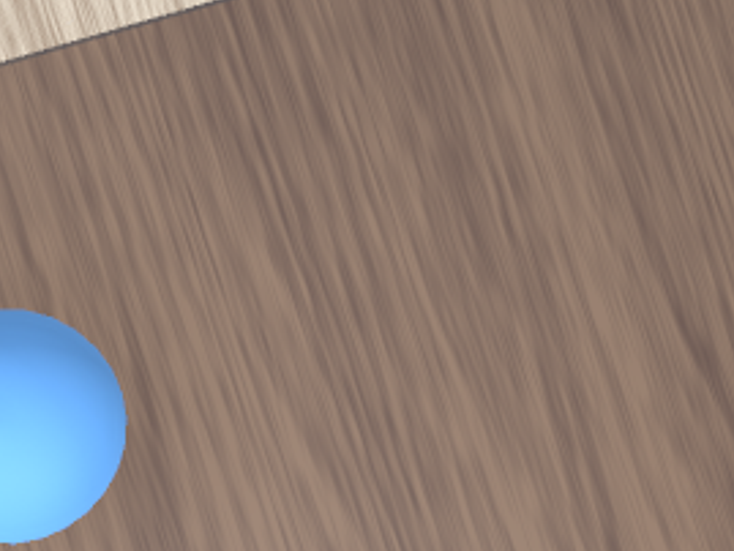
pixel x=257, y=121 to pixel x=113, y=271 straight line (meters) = 0.046
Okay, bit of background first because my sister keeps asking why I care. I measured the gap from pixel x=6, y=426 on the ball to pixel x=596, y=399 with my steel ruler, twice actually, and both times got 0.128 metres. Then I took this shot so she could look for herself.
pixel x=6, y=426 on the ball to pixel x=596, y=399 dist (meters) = 0.128
